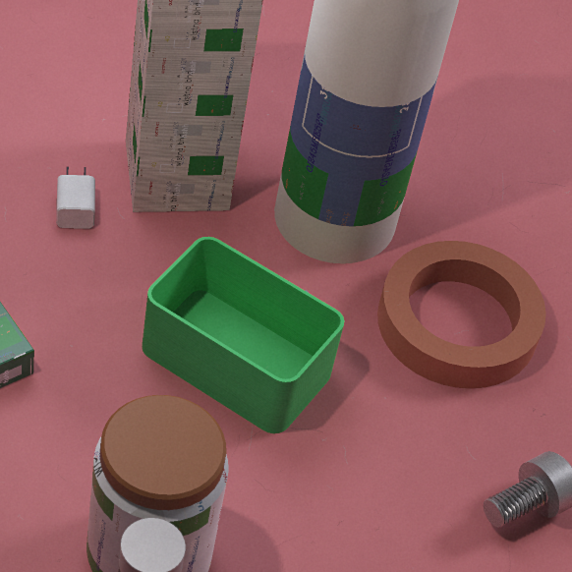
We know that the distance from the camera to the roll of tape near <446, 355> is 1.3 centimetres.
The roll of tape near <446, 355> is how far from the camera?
About 114.6 centimetres, going by the photo. Is 1.3 centimetres a typo?
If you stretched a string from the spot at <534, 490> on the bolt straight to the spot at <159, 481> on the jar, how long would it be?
26.7 centimetres
